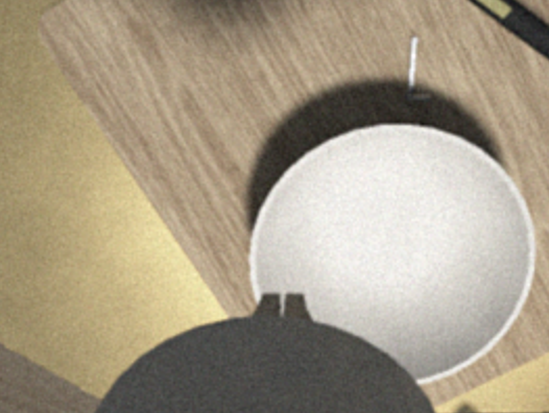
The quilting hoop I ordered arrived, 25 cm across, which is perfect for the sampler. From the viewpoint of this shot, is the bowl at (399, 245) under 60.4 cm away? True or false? True
